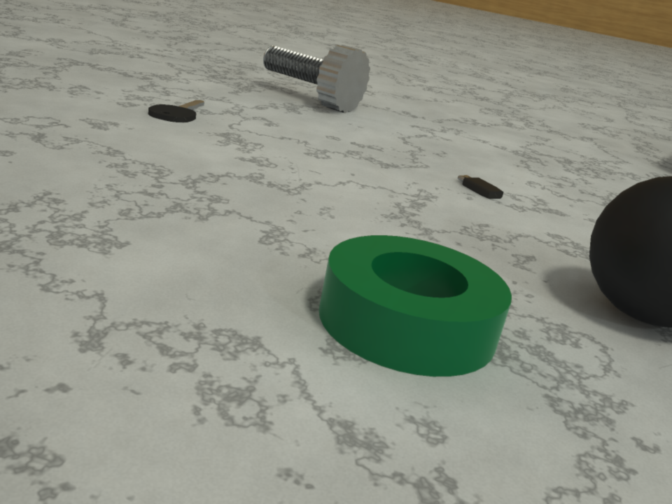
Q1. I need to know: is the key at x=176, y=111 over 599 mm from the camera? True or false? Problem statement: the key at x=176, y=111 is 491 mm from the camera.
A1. False

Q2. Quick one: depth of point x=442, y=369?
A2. 235 mm

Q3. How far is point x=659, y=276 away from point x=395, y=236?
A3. 109 mm

